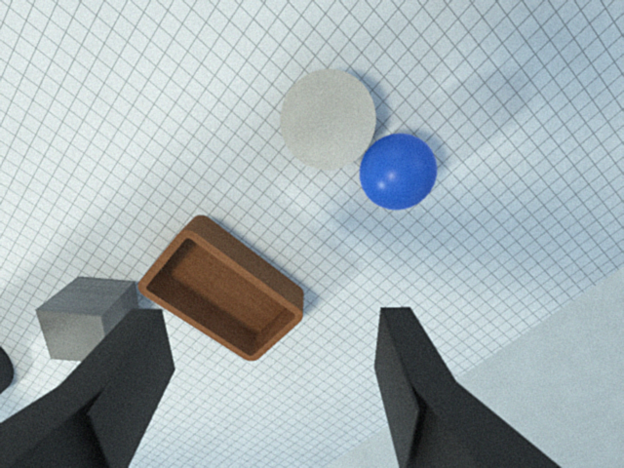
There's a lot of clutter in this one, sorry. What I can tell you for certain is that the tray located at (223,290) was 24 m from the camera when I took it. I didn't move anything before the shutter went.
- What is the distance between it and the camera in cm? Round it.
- Roughly 24 centimeters. The 24 m figure must have the wrong number or unit.
